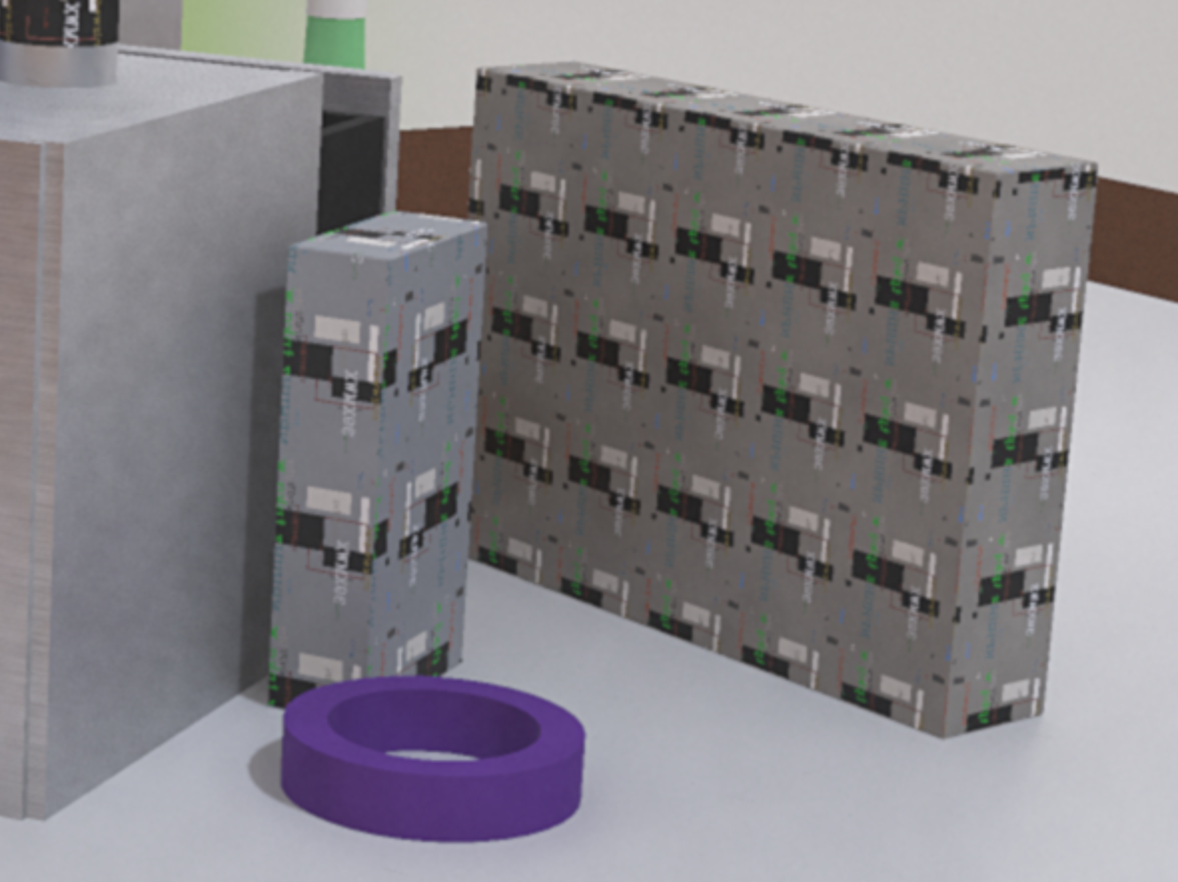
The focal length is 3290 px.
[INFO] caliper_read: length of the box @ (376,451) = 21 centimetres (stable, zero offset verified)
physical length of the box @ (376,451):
21 centimetres
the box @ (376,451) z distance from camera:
146 centimetres
